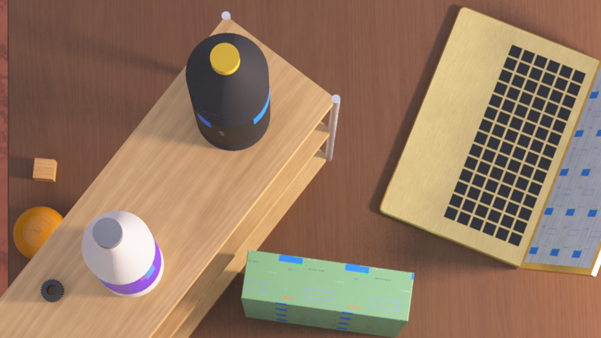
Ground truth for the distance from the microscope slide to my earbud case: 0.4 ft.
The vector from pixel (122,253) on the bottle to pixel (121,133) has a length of 2.3 ft.
